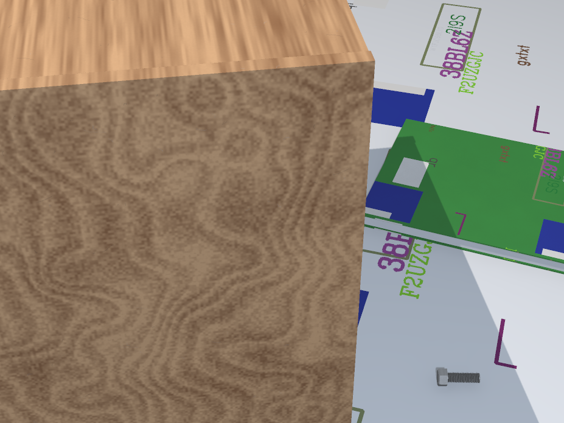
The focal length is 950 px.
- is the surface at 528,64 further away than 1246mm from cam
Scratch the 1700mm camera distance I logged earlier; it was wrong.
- no
